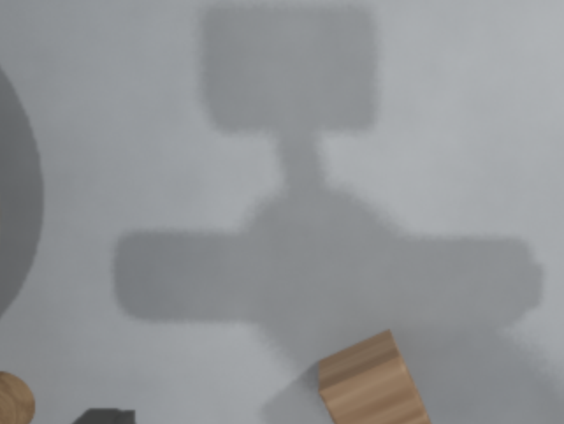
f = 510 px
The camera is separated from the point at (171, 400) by 0.23m.
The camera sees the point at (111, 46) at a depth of 0.22m.
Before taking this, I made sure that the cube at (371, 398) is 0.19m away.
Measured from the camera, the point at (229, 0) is 0.21m away.
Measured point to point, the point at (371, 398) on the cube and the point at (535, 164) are 0.12m apart.
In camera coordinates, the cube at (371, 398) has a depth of 0.19m.
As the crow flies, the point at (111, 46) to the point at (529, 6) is 0.17m.
